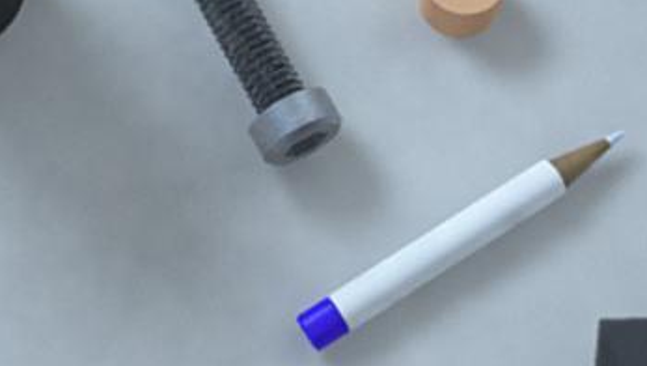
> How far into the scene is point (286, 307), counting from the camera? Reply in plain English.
35.4 cm, roughly.
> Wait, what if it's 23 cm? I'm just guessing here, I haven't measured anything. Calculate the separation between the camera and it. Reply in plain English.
Approximately 35.4 cm.
